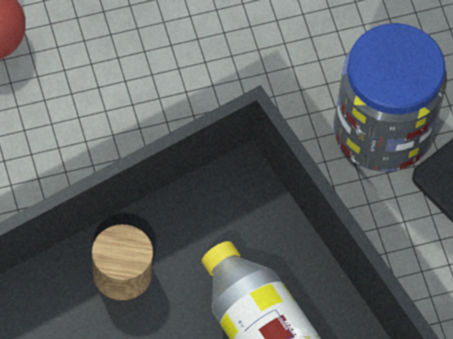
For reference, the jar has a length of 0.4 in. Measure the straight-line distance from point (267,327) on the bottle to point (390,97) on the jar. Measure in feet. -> 0.7 feet
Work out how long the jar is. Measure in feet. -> It looks closer to 0.4 feet, so I'd double-check that 0.4 in.
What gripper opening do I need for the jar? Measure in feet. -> 0.3 feet
